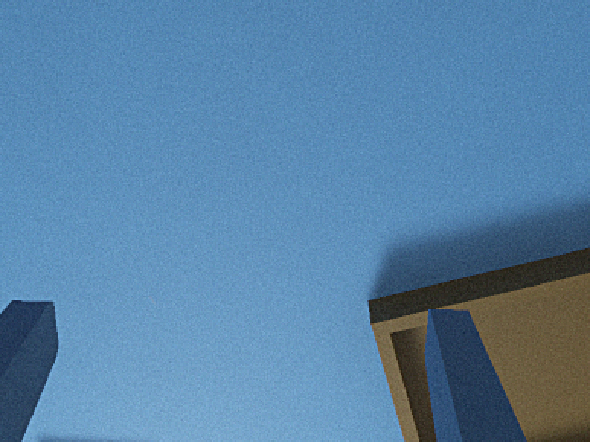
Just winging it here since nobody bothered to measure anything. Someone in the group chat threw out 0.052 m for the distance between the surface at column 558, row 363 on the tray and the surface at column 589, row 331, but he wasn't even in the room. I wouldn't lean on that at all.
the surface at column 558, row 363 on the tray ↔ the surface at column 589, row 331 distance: 0.018 m.
